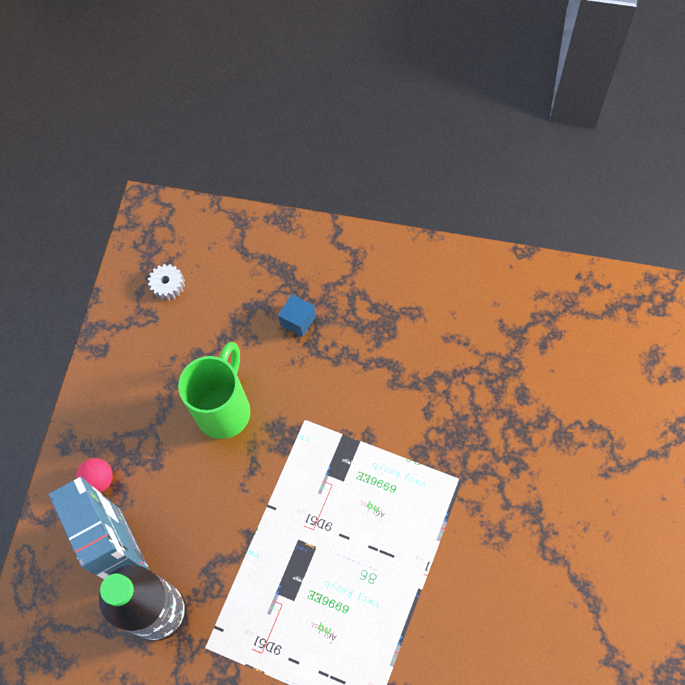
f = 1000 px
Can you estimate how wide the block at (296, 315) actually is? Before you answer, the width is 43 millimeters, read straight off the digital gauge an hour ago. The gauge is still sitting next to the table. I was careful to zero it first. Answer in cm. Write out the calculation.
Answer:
Actual span ≈ 4.3 cm (your figure)
So the width is 4.3 cm.
